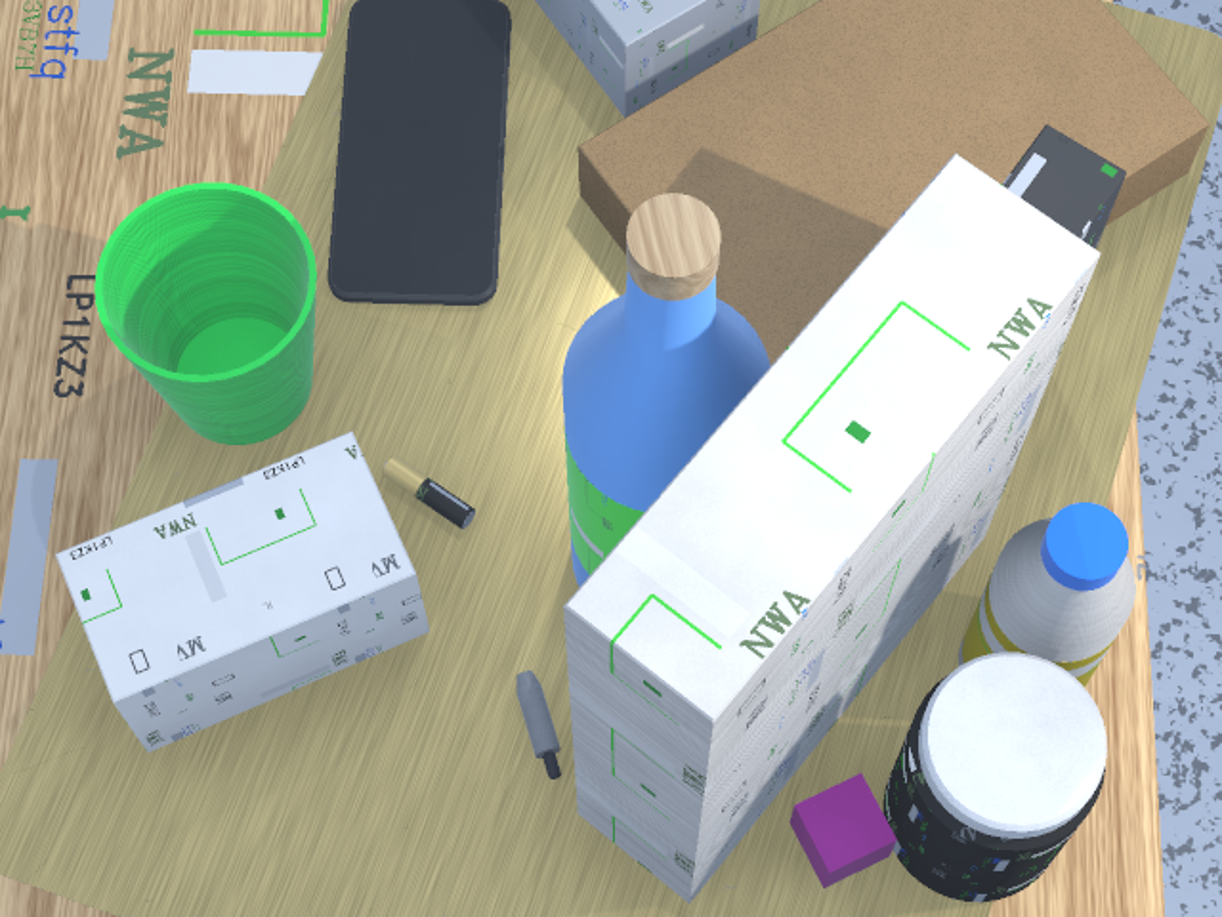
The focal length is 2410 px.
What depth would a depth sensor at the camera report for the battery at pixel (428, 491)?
Its depth is about 104 centimeters.
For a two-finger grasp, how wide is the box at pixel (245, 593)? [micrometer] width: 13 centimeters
13 centimeters
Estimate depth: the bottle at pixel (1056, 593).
It's 91 centimeters away.
